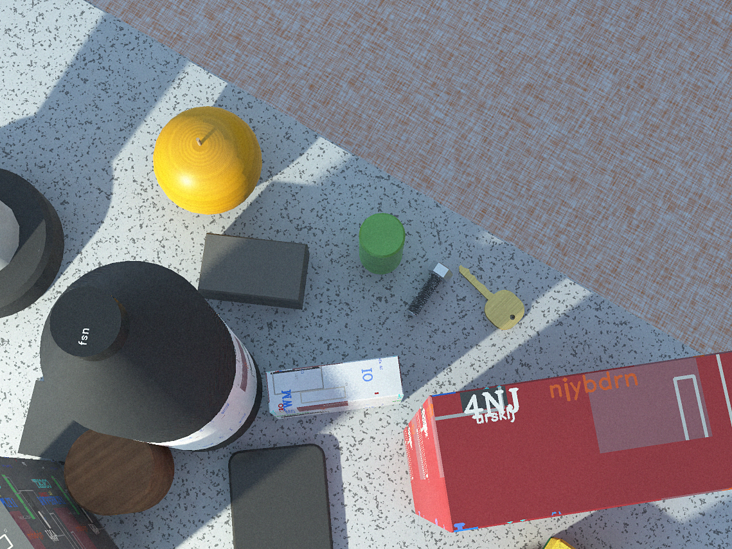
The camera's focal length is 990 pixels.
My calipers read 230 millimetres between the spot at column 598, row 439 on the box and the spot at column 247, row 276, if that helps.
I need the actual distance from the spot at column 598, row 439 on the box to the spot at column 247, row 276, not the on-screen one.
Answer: 230 millimetres
